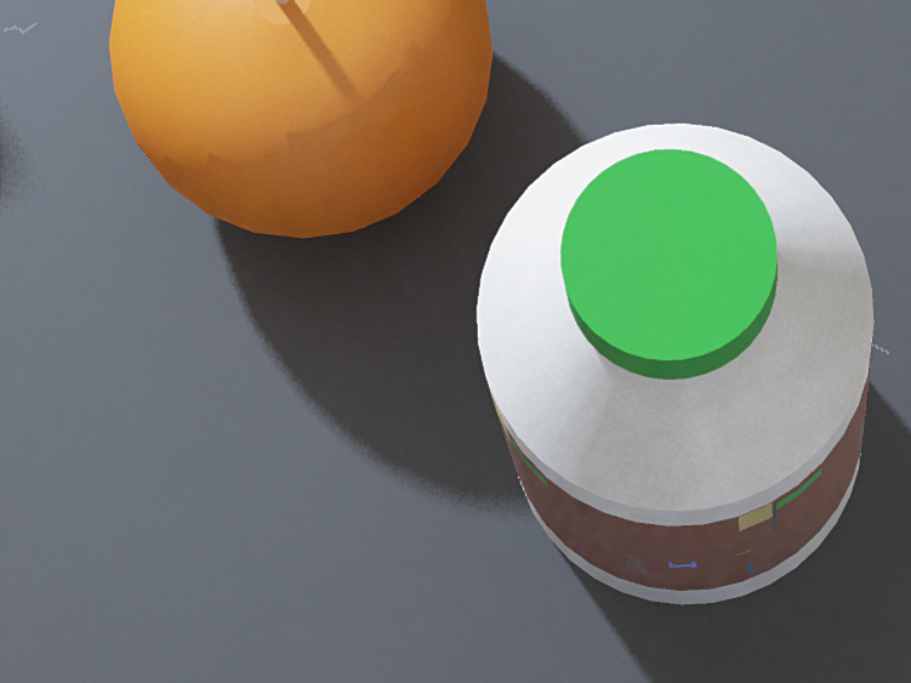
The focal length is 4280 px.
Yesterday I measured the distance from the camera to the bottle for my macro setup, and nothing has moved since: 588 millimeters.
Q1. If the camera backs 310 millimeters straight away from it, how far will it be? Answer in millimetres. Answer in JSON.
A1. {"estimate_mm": 898}

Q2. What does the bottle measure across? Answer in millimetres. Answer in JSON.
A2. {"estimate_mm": 56}

